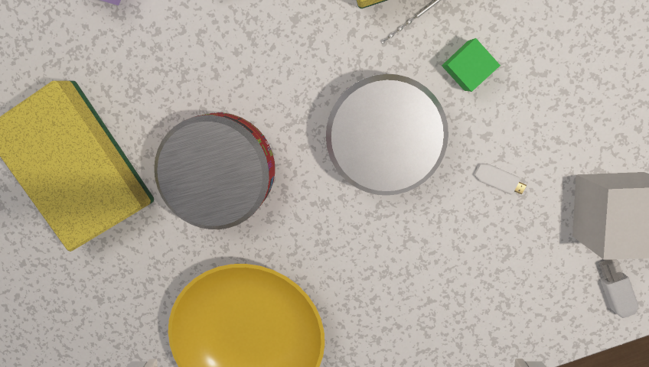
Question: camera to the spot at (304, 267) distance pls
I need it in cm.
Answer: 39.7 centimeters or so.

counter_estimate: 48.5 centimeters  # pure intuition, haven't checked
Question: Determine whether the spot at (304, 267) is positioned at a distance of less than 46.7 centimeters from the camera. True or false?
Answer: True

